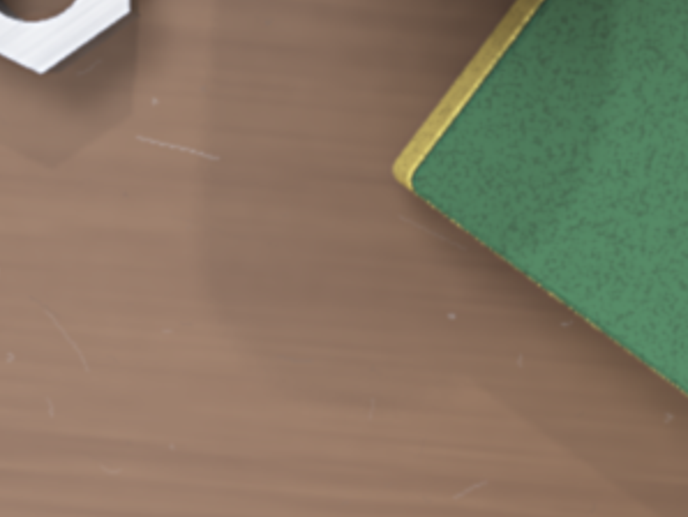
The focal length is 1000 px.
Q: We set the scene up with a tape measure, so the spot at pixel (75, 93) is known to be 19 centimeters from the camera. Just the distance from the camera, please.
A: 19 centimeters
